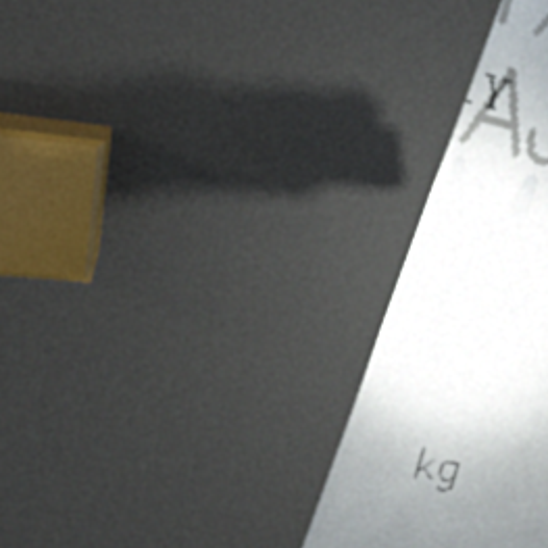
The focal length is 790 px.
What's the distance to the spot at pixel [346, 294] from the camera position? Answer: I'd say 16.9 cm.
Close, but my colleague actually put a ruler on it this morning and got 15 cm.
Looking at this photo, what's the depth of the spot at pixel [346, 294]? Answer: I'll go with the given 15 cm.
